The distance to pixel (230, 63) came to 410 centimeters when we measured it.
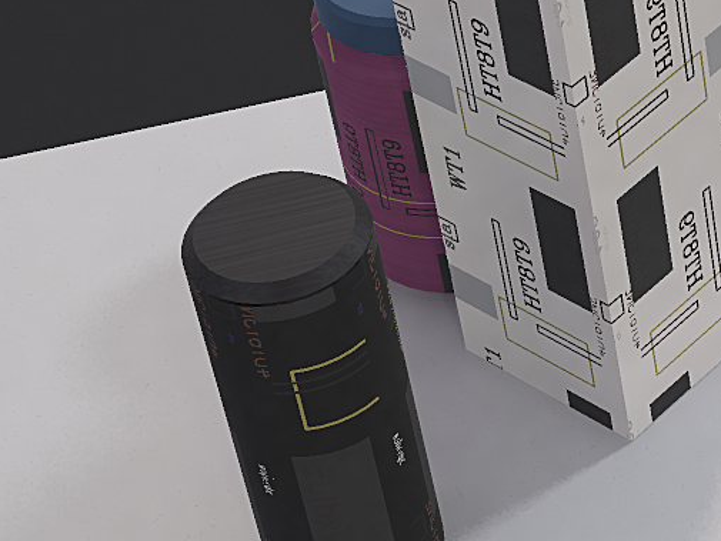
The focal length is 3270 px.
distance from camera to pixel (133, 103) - 407 centimeters
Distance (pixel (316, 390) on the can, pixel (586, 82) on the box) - 13 centimeters
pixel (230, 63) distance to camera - 410 centimeters
